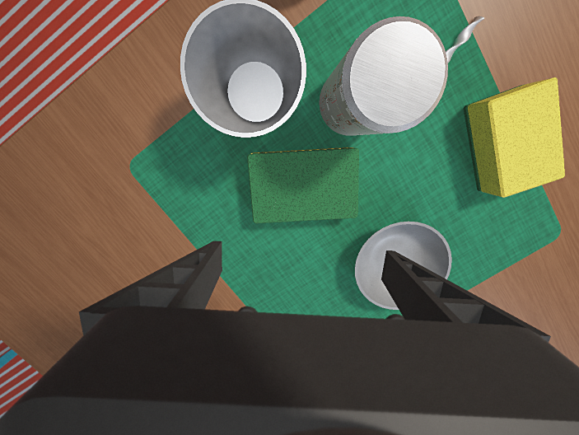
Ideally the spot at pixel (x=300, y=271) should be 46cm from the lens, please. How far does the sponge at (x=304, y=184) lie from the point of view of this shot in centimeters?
Approx. 28.2cm.
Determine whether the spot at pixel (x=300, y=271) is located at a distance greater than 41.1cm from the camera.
No.
